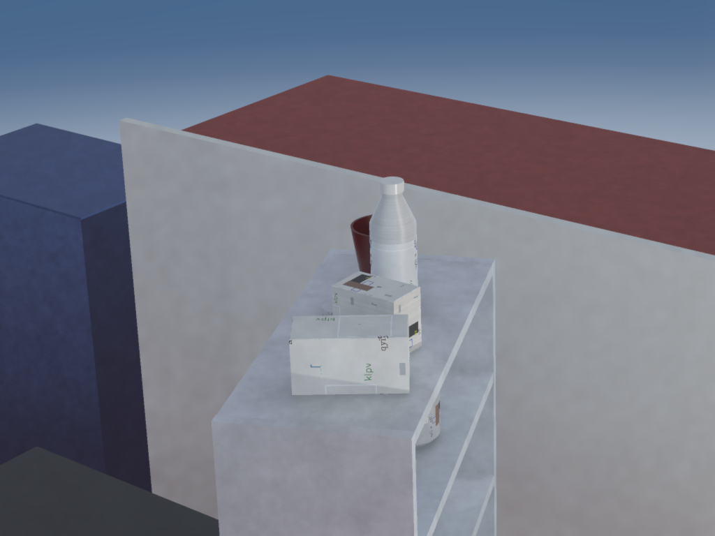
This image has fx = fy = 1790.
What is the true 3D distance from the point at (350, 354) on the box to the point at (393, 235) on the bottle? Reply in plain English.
Estimated: 21 cm.

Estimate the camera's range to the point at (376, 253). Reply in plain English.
Approximately 223 cm.

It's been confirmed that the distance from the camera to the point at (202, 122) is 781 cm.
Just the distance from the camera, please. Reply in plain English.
Depth: 781 cm.

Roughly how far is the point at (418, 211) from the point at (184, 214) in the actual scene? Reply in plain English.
It comes to 57 cm.

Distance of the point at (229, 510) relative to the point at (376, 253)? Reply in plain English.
It comes to 38 cm.

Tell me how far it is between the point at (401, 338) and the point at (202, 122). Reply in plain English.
Straight line: 586 cm.

